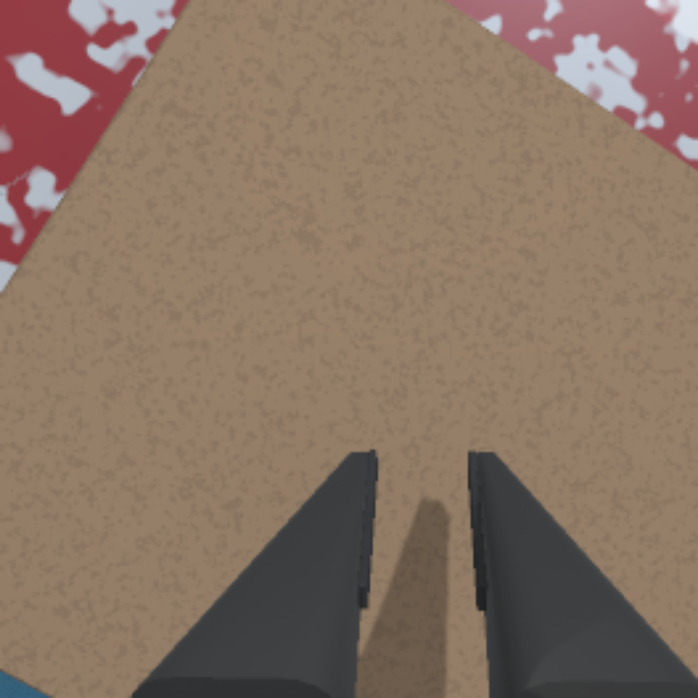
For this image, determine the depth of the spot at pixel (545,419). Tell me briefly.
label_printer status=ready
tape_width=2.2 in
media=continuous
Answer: I'd estimate 6.6 in.
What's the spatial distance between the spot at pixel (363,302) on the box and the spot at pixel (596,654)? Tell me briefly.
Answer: Close to 3.4 in.
